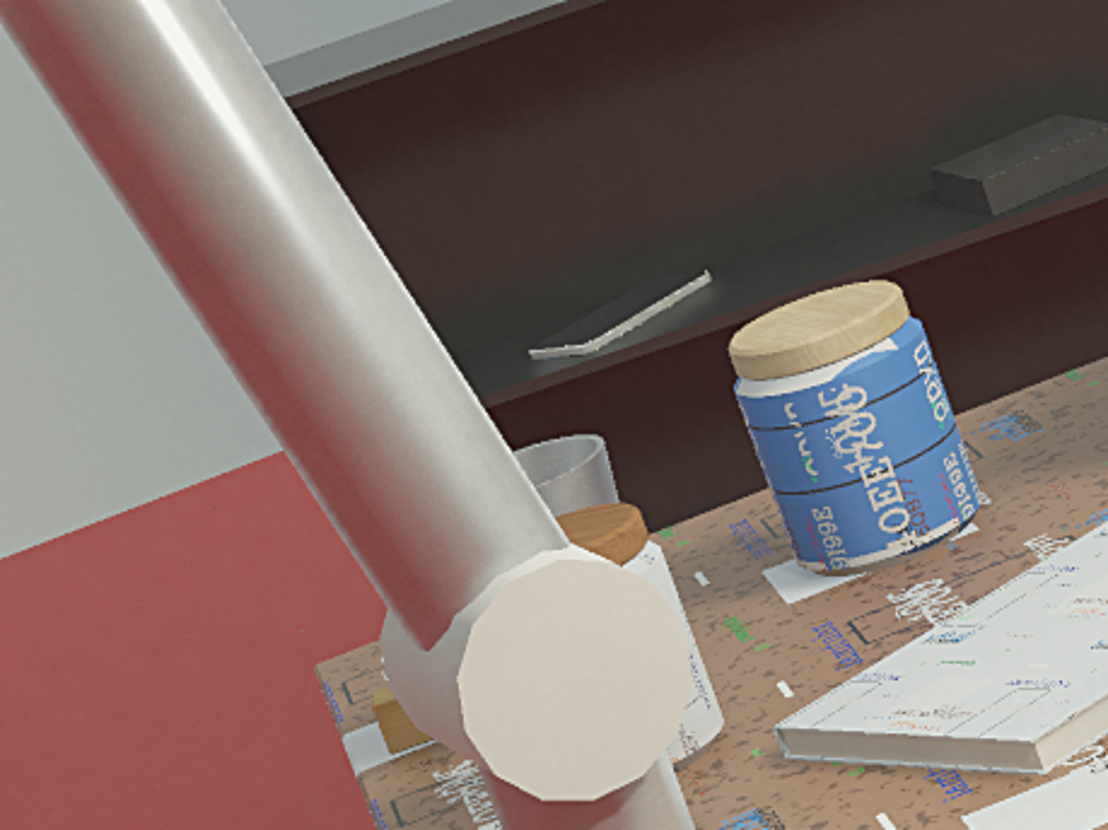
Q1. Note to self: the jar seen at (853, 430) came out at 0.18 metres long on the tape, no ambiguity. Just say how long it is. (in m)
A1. It's 0.18 metres.

